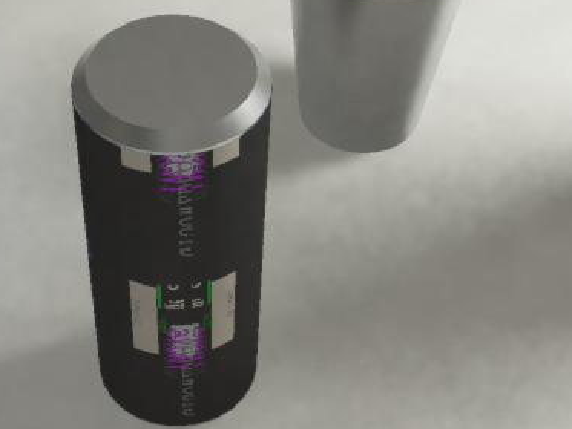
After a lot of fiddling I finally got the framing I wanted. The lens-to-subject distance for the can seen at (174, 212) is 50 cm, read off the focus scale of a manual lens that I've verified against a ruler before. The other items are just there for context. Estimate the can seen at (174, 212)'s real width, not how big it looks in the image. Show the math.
Distance from the camera ≈ 50.0 cm (your figure)
Opposite edges: (85, 221), (264, 221)
Size in the image = 264 - 85 = 179 px
Focal length ≈ 1300 px
Actual size = distance from the camera × size in the image / focal length = 50.0 × 179 / 1300 = 6.9 cm
